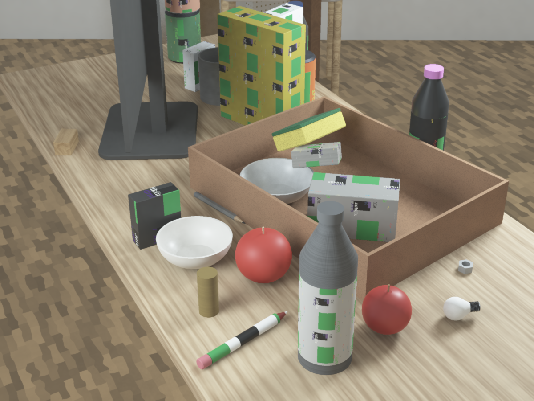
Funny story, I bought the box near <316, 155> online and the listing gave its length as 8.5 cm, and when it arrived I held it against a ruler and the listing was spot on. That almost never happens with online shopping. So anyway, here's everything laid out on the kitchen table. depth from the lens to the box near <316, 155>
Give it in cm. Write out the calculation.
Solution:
True size ≈ 8.5 cm (from the question)
Opposite edges: (291, 157), (341, 153)
Apparent size = sqrt((341 - 291)^2 + (157 - 153)^2) = 50 px
Focal length ≈ 860 px
Distance from the camera = focal length * true size / apparent size = 860 * 8.5 / 50 = 146.2 cm
